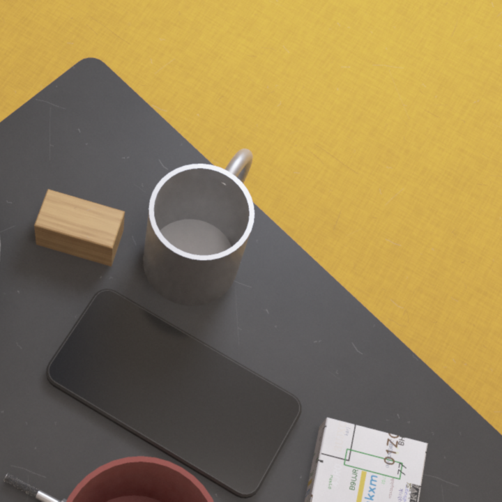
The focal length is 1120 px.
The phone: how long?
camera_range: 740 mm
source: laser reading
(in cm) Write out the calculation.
Depth = 74.0 cm (as stated)
Edge pixels: (71, 329), (278, 453)
Apparent size = sqrt((278 - 71)**2 + (453 - 329)**2) = 241 px
Actual size = depth * apparent size / focal length = 74.0 * 241 / 1120 = 15.9 cm
